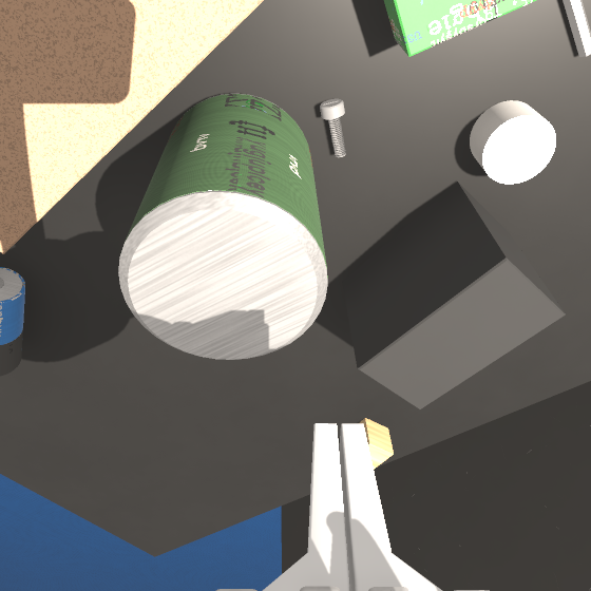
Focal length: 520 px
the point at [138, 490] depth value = 0.449 meters
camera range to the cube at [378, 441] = 0.388 meters
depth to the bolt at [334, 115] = 0.244 meters
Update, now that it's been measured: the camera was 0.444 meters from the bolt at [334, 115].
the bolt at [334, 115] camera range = 0.444 meters
